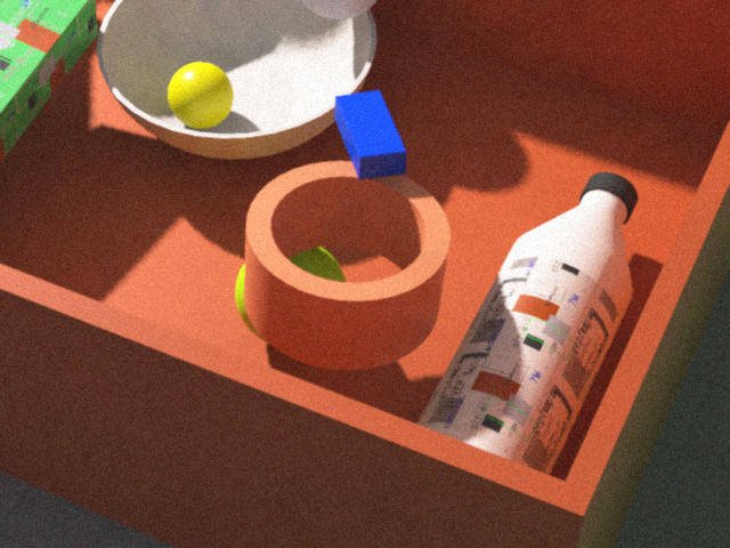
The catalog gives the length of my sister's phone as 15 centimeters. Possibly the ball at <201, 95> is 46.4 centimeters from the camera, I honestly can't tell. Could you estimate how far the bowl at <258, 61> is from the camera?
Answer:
97.7 centimeters.
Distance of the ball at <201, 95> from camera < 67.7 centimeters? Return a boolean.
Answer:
False
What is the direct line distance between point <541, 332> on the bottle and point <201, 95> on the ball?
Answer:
27.5 centimeters.
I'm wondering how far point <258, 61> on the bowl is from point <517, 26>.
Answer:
16.5 centimeters.
